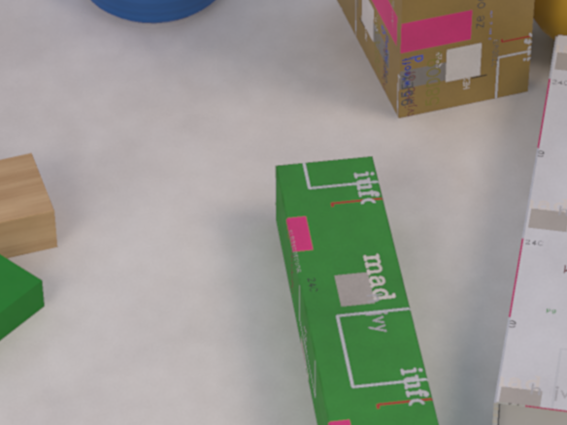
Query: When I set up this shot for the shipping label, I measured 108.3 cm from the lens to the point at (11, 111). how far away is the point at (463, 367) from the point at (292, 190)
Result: 9.1 cm
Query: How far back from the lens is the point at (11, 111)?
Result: 108.3 cm
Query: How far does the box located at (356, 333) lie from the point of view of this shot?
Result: 95.1 cm
